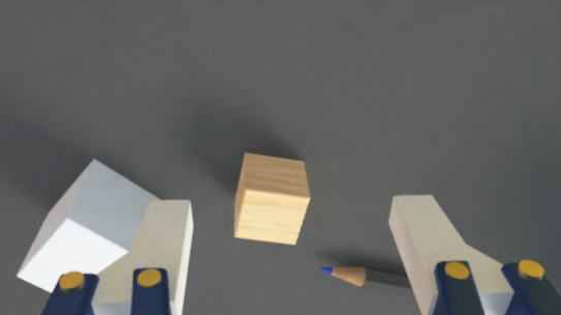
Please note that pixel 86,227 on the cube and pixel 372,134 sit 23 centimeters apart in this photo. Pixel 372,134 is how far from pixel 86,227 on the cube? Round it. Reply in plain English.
Straight line: 23 centimeters.

